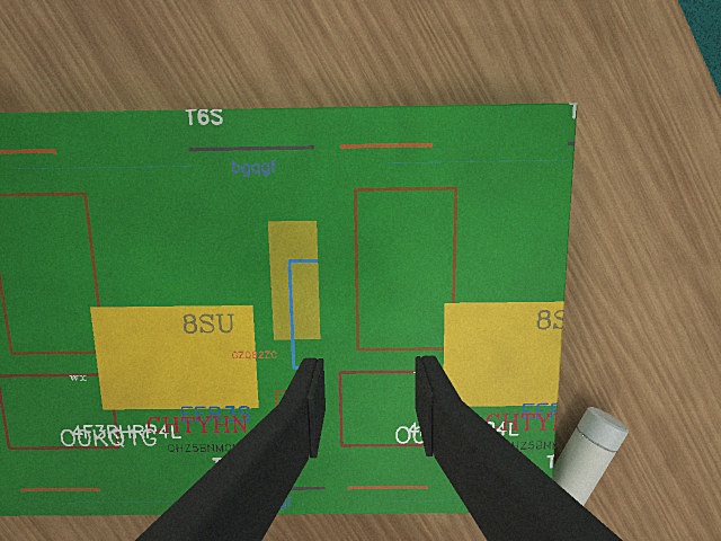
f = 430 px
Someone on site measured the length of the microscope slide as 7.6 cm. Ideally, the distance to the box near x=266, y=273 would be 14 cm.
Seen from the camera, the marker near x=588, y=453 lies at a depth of 20 cm.
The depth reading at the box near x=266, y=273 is 18 cm.
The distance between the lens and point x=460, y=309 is 18.2 cm.
